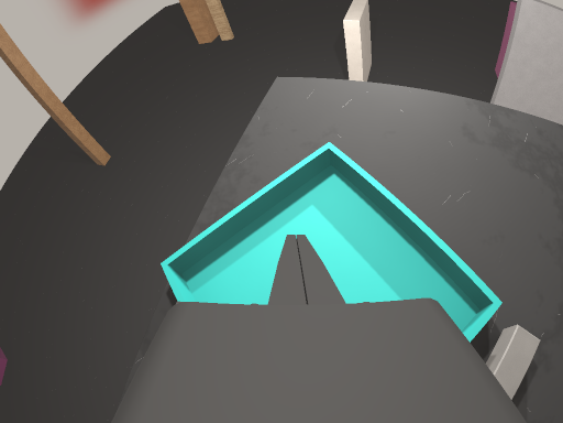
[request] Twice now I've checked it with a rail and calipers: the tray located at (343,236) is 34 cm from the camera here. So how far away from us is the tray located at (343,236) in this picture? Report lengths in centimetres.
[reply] 34 cm.
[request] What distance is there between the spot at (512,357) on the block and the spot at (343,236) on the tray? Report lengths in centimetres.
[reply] ~24.2 cm.
